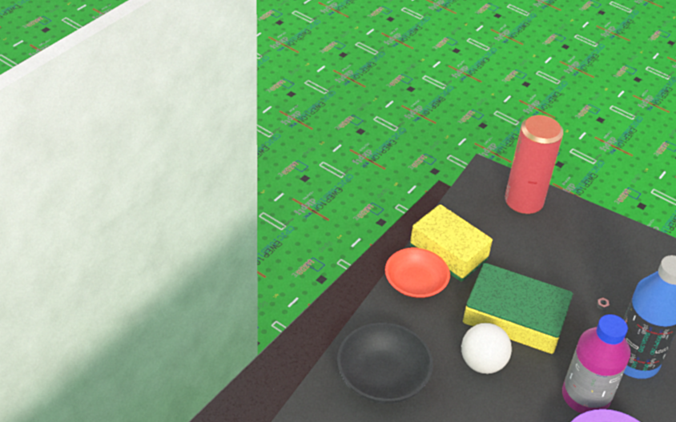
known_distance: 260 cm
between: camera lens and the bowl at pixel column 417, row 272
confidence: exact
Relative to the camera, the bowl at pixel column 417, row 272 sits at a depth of 260 cm.
